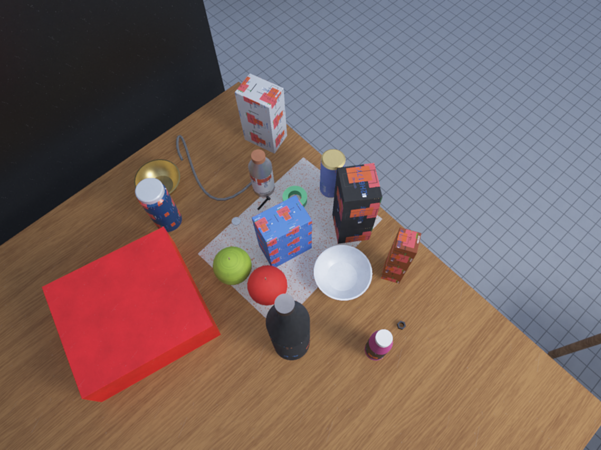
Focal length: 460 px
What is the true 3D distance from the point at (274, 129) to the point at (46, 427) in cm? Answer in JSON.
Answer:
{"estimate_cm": 76.9}
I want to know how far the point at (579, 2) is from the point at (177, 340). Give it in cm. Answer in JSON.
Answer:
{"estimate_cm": 265}
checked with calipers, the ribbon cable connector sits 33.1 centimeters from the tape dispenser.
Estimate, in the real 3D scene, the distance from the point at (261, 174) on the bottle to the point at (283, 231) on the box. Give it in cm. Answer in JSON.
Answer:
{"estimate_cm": 17.4}
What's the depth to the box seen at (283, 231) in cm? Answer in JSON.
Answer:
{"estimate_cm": 89.3}
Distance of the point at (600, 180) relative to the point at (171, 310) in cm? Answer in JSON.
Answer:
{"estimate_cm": 187.2}
